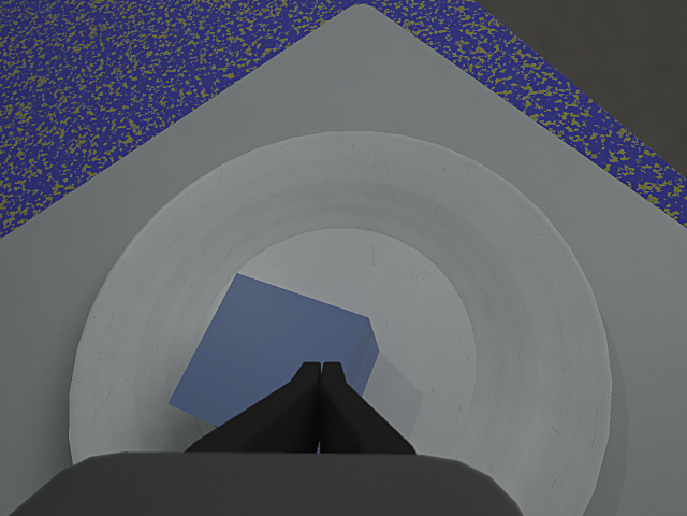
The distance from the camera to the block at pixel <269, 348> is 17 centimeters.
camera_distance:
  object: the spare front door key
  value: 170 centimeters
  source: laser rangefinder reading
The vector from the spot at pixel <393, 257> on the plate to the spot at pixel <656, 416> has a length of 11 centimeters.
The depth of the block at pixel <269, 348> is 17 centimeters.
